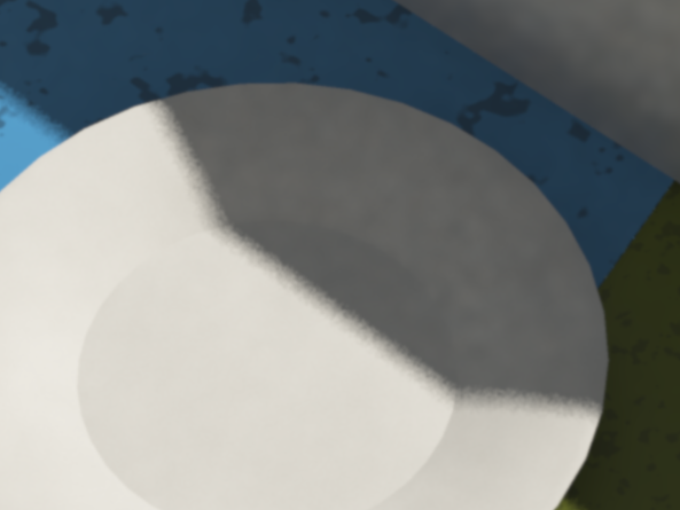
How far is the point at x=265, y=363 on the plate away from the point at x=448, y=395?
~5.1 cm

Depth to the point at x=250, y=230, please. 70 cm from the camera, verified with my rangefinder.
That's 70 cm.

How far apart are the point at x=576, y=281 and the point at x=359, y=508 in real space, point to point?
Straight line: 8.8 cm.

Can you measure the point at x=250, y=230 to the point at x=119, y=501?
I get 9.6 cm.

